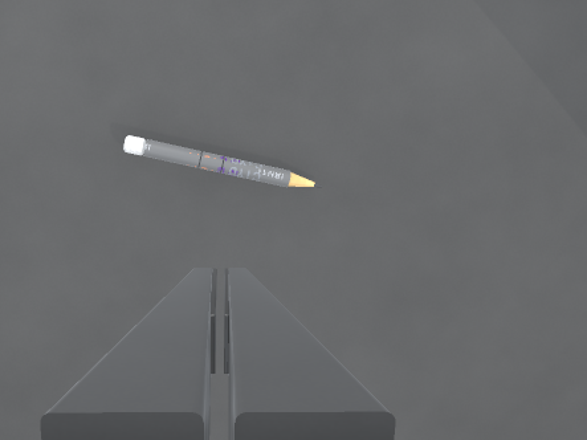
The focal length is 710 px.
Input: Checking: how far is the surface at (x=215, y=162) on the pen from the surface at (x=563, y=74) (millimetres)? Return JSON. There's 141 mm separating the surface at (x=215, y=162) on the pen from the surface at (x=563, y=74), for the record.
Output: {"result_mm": 141}
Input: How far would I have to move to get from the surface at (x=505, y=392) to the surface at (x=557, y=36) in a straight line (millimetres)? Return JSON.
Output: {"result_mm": 157}
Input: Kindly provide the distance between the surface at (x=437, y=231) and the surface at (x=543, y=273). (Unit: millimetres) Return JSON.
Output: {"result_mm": 52}
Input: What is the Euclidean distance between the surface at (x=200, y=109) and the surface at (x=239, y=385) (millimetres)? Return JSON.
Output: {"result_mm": 195}
